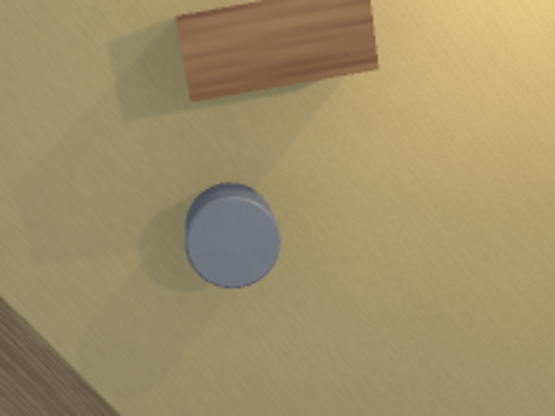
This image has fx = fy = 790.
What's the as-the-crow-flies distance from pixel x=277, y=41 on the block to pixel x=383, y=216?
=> Somewhere around 10.2 cm.
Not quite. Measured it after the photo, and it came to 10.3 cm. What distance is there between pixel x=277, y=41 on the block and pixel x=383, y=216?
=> It's 10.3 cm.
